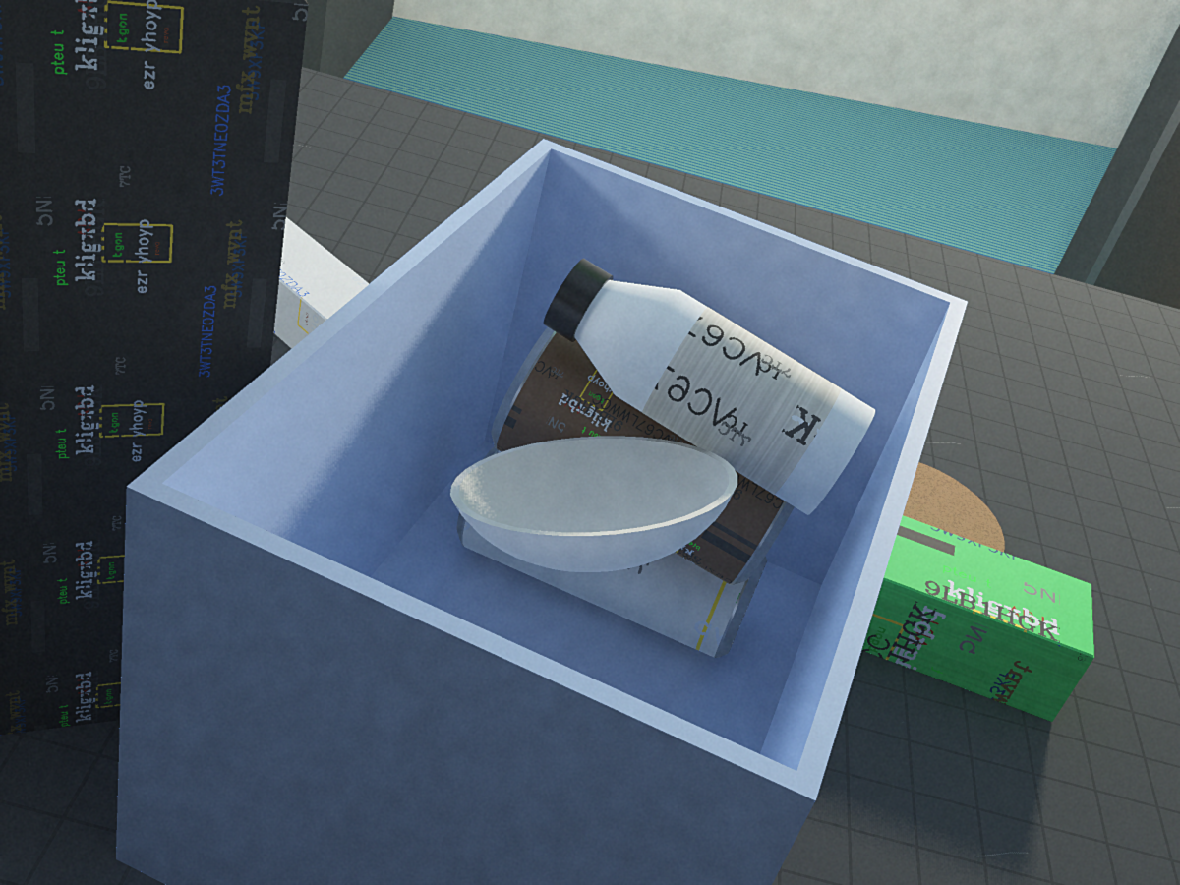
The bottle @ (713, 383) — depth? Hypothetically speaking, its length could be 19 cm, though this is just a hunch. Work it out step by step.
True span ~ 12.4 cm
Edge pixels: (559, 289), (846, 465)
Span in pixels = sqrt((846 - 559)**2 + (465 - 289)**2) = 337 px
Focal length ~ 1330 px
Depth = focal length * true span / span in pixels = 1330 * 12.4 / 337 = 48.9 cm
